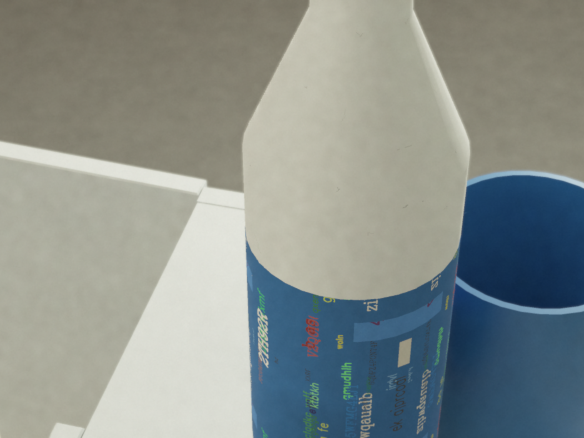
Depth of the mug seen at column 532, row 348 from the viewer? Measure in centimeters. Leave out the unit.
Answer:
49
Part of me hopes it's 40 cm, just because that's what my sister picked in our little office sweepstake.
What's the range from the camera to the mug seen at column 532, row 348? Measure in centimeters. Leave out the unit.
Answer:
49
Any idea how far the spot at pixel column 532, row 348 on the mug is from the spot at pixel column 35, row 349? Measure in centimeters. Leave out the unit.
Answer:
43
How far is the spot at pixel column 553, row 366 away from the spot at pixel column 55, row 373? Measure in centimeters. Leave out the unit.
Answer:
43
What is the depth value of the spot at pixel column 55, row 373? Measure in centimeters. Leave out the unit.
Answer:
83
